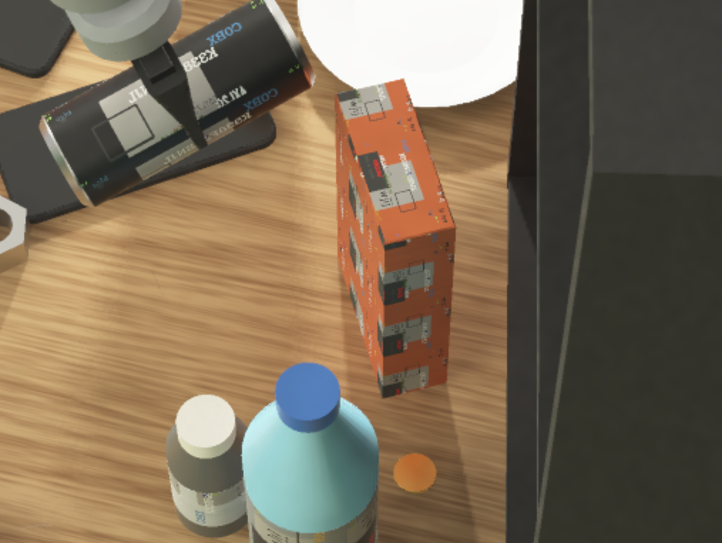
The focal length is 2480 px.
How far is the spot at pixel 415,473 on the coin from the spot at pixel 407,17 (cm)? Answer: Roughly 30.4 centimetres.
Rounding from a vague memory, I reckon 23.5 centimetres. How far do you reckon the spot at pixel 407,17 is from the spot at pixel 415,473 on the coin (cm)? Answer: Roughly 30.4 centimetres.
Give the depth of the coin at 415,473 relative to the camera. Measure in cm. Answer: Roughly 135.6 centimetres.
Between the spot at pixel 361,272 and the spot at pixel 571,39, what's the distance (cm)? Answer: Roughly 25.2 centimetres.
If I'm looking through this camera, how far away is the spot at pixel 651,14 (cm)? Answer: Roughly 79.4 centimetres.
